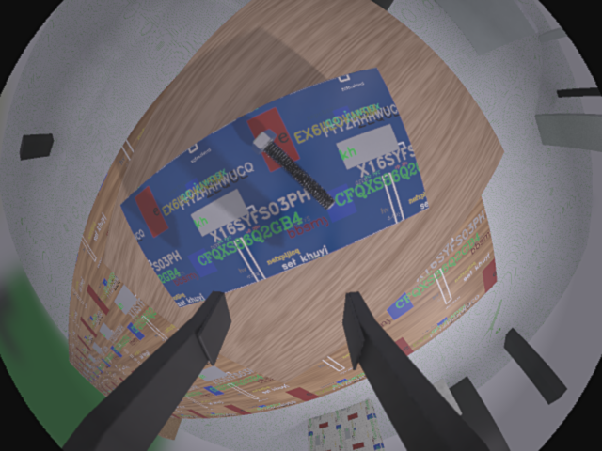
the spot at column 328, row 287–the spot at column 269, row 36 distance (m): 0.276
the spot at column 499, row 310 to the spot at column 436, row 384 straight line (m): 0.983
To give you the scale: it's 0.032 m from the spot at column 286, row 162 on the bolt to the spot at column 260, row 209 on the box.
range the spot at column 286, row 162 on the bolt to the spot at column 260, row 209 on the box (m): 0.032
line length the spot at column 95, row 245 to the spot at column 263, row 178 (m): 0.322
